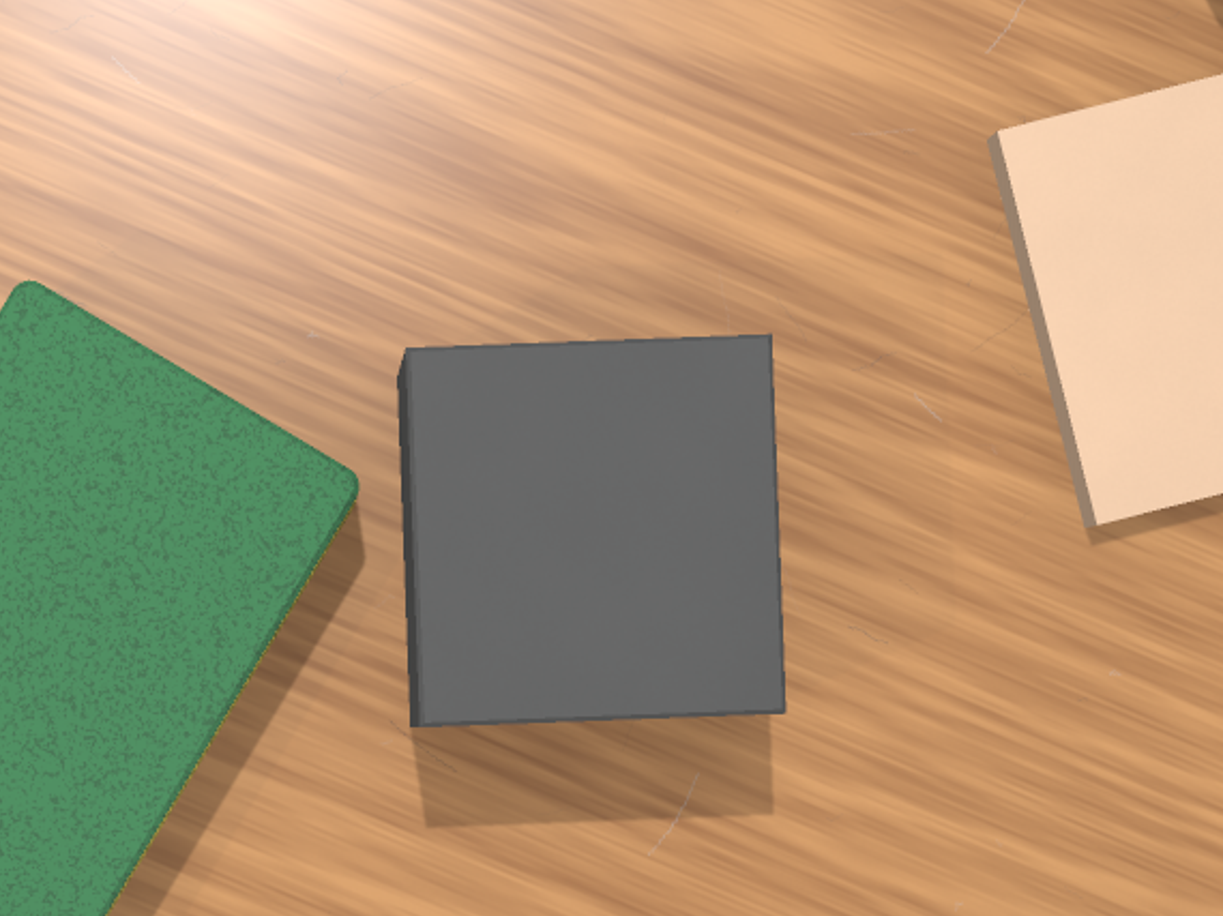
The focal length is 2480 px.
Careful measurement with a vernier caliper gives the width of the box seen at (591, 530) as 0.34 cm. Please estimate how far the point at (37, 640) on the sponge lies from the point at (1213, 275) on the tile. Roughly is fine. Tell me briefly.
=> Roughly 22 cm in a straight line.
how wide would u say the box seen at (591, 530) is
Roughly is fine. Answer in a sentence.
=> It looks closer to 6 cm, so I'd double-check that 0.34 cm.
